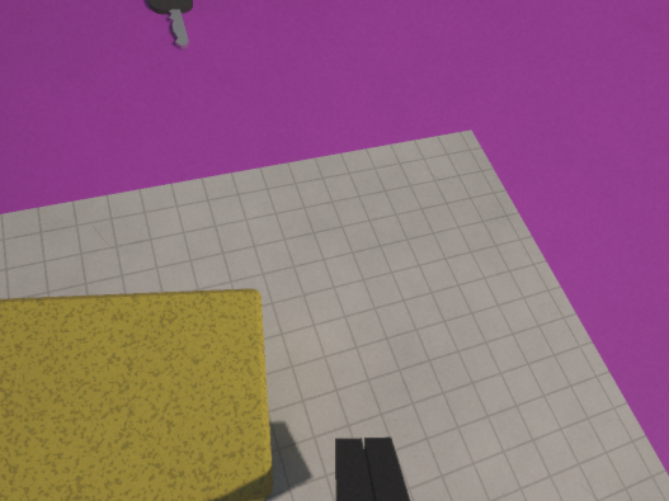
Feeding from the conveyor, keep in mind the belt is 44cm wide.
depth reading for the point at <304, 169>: 24.5cm
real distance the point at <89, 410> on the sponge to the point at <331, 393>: 8.6cm
